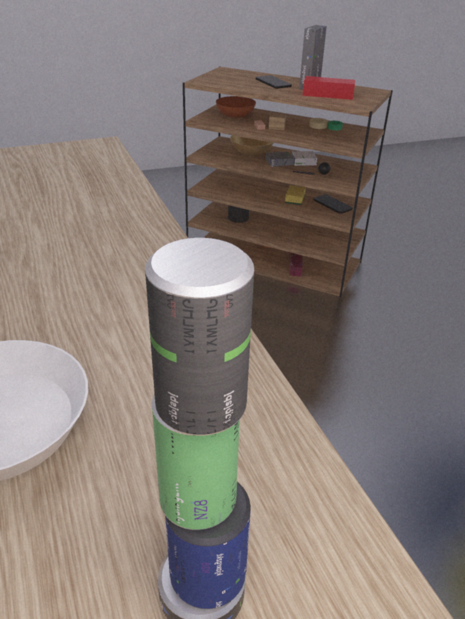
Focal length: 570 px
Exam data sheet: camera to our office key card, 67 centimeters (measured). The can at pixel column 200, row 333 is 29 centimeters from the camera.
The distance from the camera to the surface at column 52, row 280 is 89.9 centimeters.
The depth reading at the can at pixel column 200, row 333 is 29 centimeters.
